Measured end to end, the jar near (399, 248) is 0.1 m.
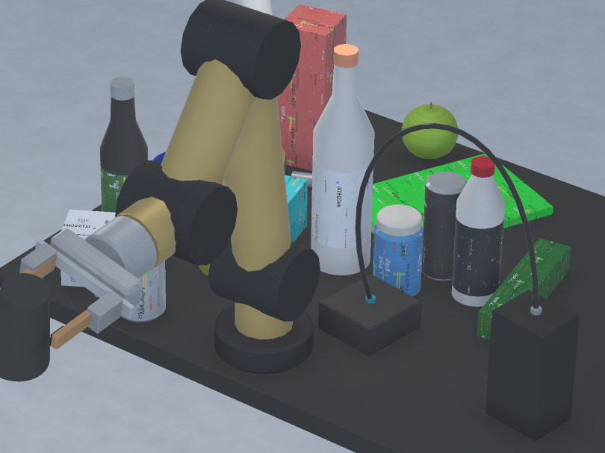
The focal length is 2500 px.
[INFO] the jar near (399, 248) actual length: 0.1 m.
